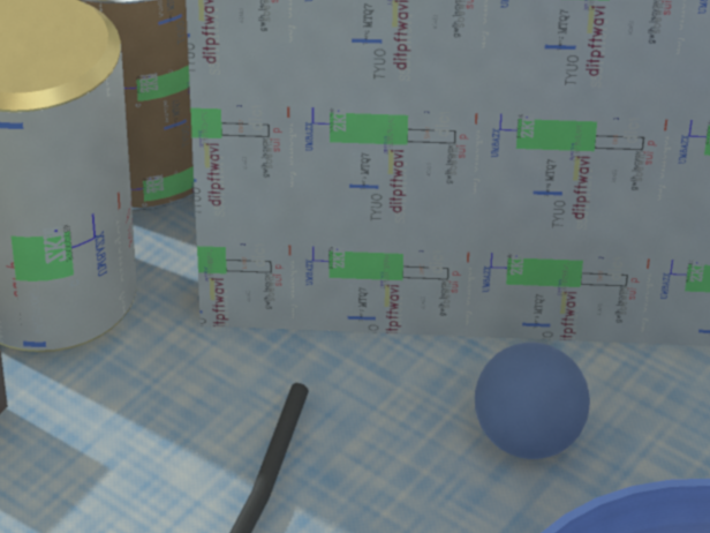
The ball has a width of 4 cm.
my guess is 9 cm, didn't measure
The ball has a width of 4 cm.
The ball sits 71 cm from the camera.
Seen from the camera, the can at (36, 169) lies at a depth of 72 cm.
